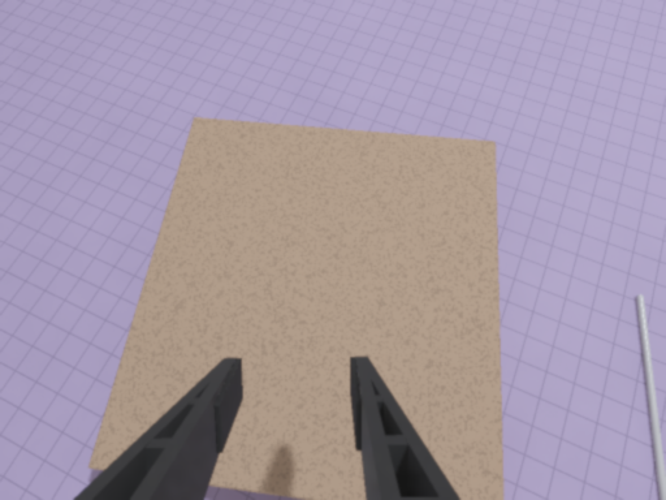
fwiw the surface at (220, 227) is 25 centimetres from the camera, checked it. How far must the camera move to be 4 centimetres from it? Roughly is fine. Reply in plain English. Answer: Going by the figure you gave, it's 21 centimetres.
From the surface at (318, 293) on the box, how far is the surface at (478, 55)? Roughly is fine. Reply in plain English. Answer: Going straight from the surface at (318, 293) on the box to the surface at (478, 55) covers 22 centimetres.
